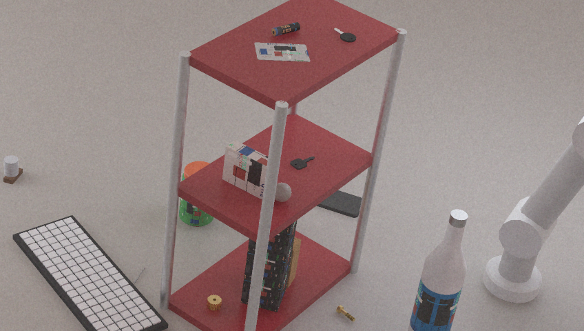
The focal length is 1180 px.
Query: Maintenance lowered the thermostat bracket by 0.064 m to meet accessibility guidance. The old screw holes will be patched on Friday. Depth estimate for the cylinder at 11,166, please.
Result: 2.42 m.
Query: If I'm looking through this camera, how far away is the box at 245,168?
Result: 2.02 m.
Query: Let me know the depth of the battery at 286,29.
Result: 1.96 m.
